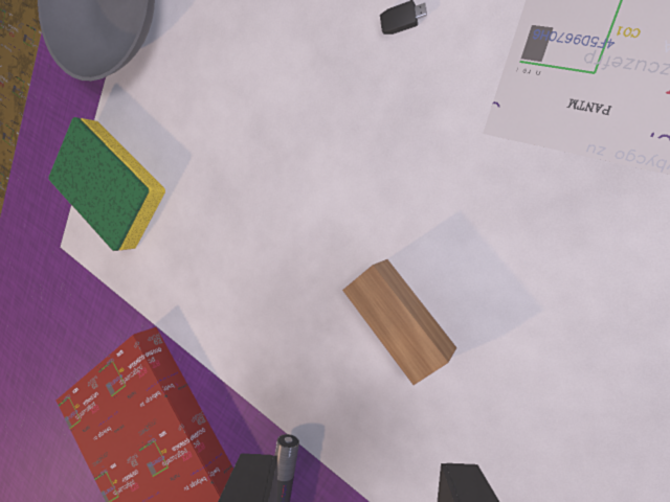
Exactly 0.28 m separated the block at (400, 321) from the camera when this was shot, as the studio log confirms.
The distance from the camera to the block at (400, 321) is 0.28 m.
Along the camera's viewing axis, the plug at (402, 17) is 0.28 m out.
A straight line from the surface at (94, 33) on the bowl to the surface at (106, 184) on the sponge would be 0.14 m long.
